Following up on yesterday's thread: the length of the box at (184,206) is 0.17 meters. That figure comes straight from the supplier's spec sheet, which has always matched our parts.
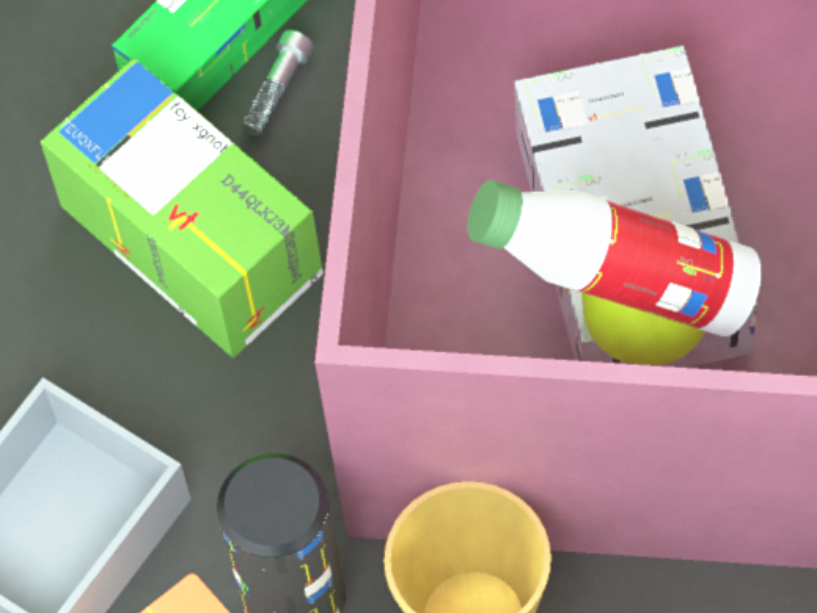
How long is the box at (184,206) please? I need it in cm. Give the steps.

Real size: about 17.0 cm (given)
Answer: 17.0 cm
